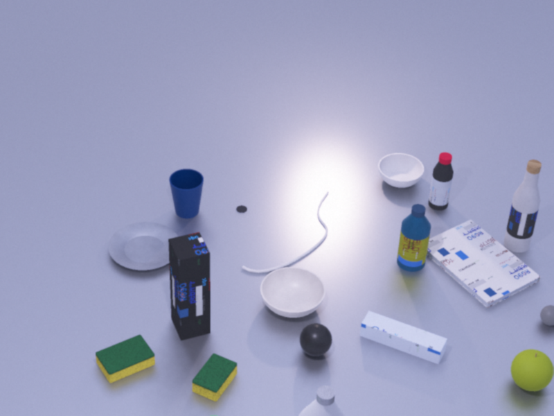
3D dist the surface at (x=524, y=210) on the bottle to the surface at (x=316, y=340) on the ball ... 0.6 meters
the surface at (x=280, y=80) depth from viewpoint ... 3.1 meters
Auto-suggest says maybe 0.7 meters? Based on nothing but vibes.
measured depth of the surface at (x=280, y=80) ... 3.1 meters
